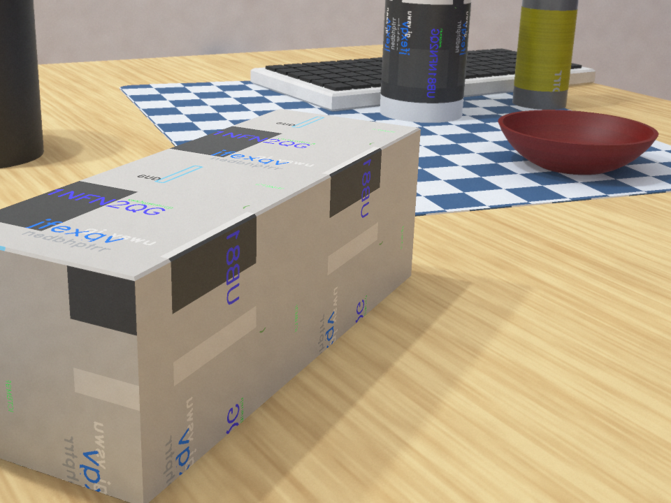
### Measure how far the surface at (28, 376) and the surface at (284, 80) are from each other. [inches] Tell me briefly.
They're about 22.8 inches apart.

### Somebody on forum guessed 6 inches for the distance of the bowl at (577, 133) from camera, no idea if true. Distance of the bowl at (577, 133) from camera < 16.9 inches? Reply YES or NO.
NO

